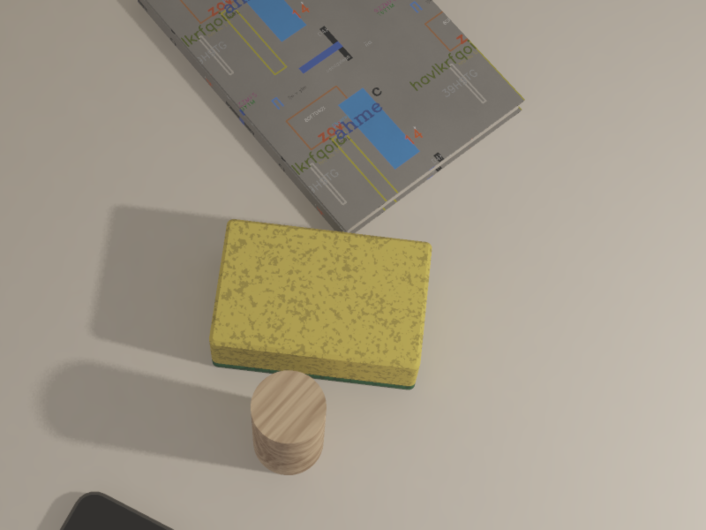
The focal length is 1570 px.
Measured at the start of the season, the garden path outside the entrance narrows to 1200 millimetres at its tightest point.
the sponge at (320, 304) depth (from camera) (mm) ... 799
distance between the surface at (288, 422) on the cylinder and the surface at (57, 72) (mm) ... 265
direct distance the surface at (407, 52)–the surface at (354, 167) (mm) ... 78
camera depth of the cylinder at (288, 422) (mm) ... 751
